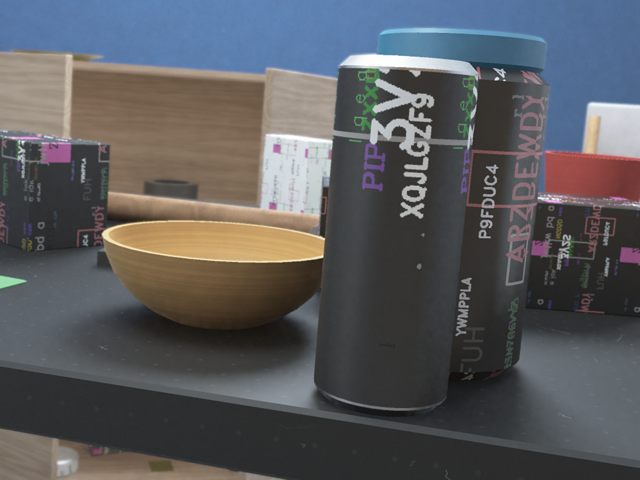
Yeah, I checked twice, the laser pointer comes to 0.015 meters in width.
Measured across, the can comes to 0.05 meters.
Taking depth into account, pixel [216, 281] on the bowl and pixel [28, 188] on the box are 0.24 meters apart.
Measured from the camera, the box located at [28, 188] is 0.59 meters away.
